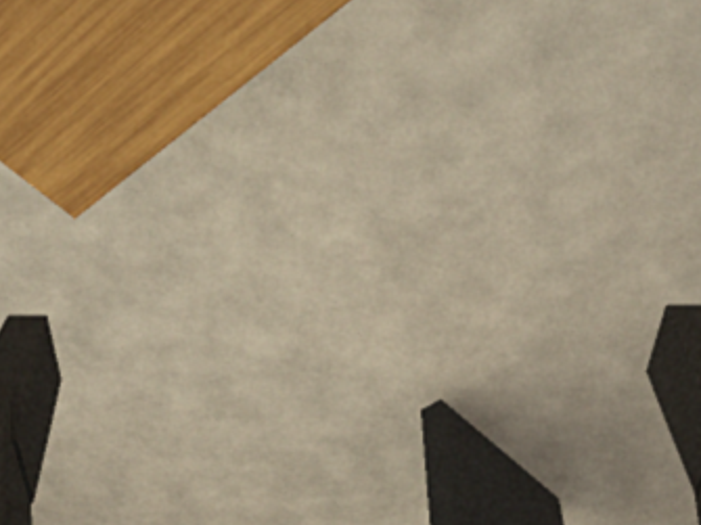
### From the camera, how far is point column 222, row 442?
155 cm

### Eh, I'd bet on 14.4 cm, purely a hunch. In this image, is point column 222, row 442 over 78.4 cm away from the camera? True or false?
True

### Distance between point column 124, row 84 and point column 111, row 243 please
87.5 cm

